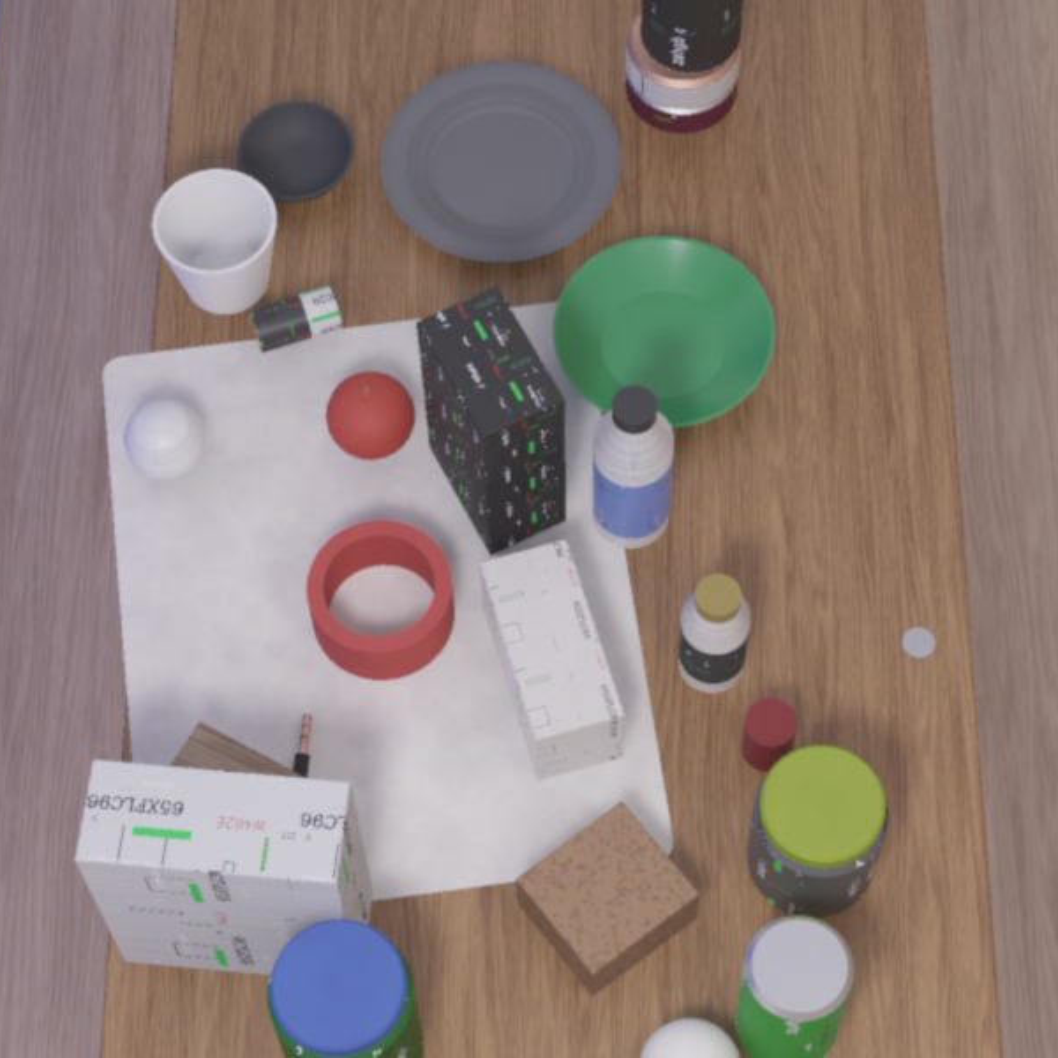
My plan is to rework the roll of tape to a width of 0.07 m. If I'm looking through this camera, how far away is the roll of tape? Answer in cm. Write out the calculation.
Real size ≈ 9.8 cm
Opposite edges: (307, 600), (452, 600)
Size in the image = 452 − 307 = 145 px
Focal length ≈ 2740 px
Distance from the camera = focal length × real size / size in the image = 2740 × 9.8 / 145 = 185.2 cm
